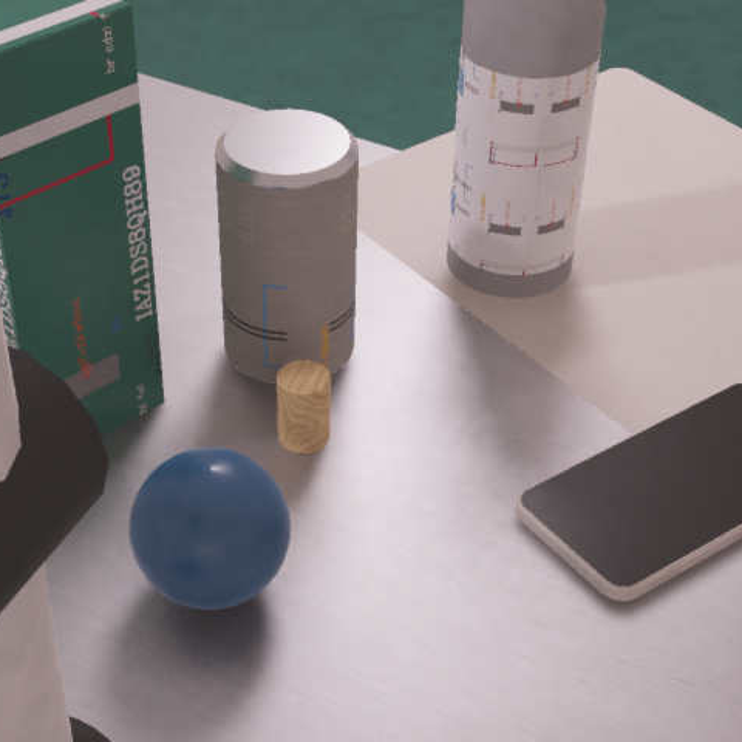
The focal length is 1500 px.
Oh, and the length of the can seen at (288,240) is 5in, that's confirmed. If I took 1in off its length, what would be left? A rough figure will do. It works out to 4in.
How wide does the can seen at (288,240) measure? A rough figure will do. 3in wide.
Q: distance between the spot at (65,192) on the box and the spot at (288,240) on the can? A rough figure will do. 5in
